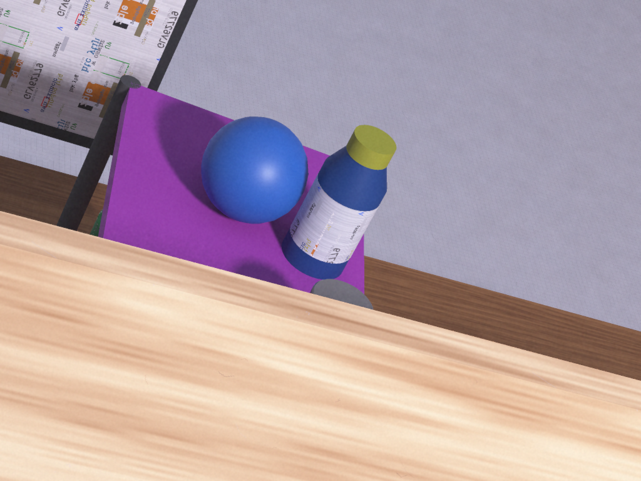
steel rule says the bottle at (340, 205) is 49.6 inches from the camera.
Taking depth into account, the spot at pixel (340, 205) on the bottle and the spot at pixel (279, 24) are 91.5 inches apart.
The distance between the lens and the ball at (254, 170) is 49.6 inches.
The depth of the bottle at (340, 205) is 49.6 inches.
